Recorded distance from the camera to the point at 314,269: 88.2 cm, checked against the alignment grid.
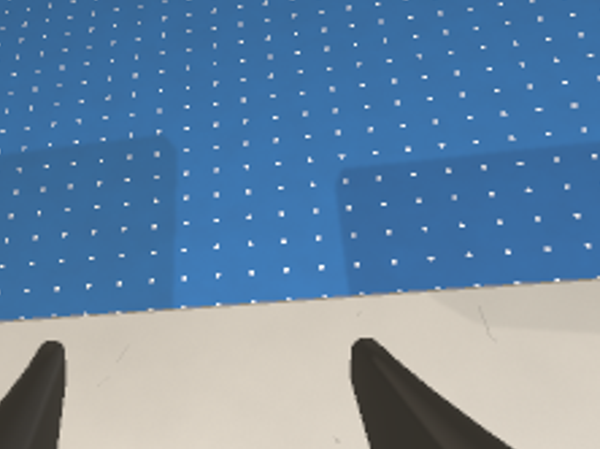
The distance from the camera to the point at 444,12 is 110.7 cm.
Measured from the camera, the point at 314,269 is 88.2 cm away.
